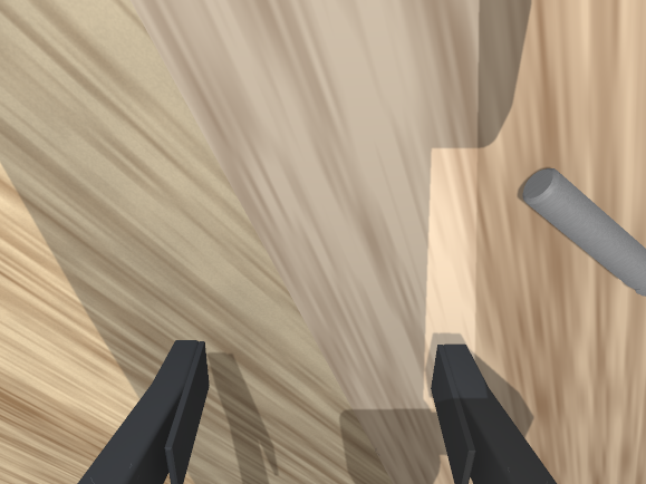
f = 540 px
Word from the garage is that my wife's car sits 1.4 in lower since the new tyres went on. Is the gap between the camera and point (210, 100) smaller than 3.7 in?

no

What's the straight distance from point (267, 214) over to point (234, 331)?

Somewhere around 2.2 in.

